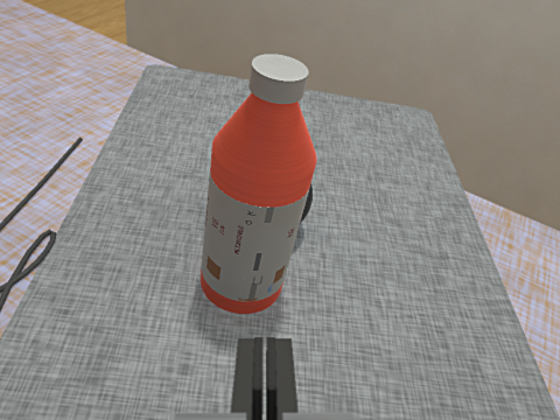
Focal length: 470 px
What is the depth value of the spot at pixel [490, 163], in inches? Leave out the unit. 32.2
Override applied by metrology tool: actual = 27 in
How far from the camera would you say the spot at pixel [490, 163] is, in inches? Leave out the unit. 27
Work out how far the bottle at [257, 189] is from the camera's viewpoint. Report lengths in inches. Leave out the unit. 8.6
